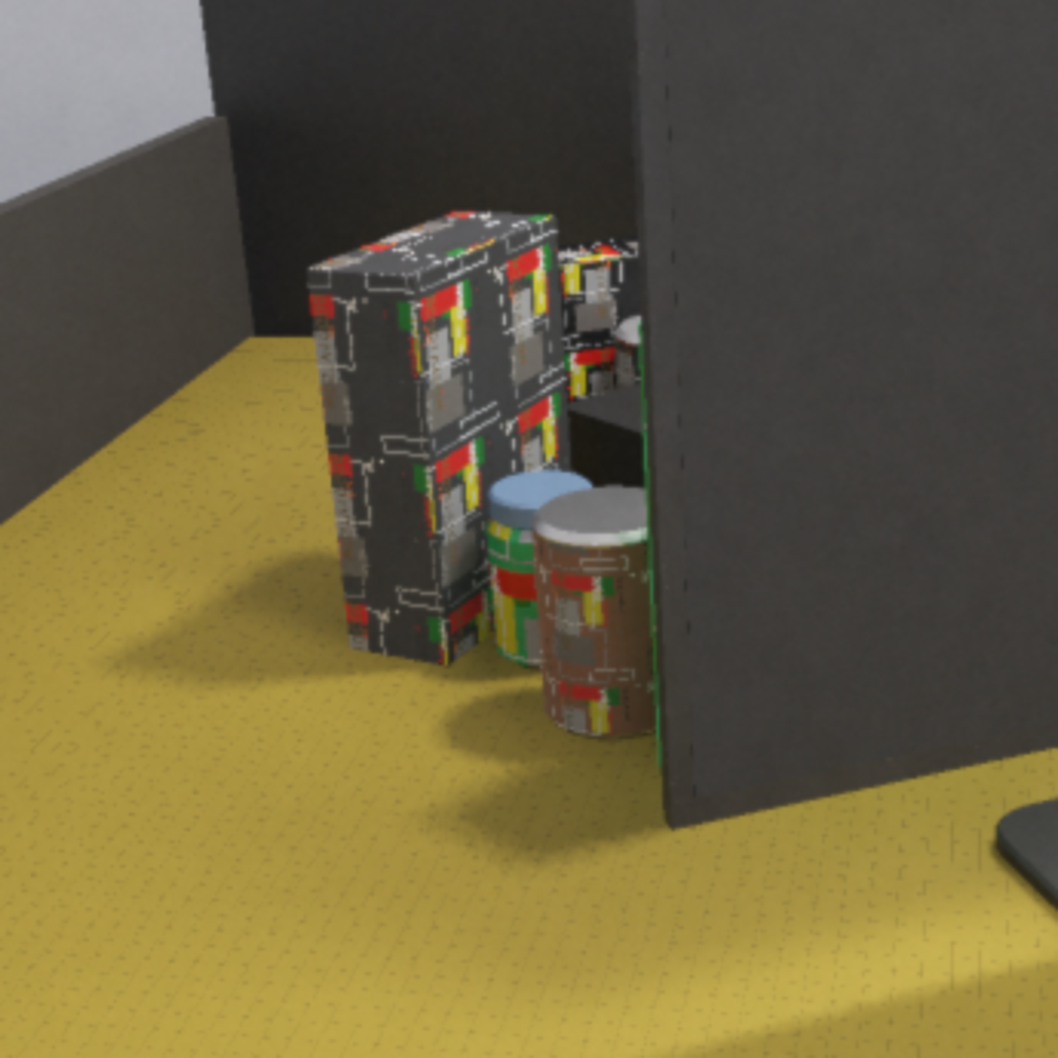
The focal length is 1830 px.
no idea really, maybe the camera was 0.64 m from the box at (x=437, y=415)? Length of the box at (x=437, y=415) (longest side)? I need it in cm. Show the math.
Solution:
Depth ≈ 100.5 cm
Opposite edges: (430, 220), (457, 658)
Apparent size = √((457 - 430)² + (658 - 220)²) = 439 px
Real size = depth × apparent size / focal length = 100.5 × 439 / 1830 = 24.1 cm
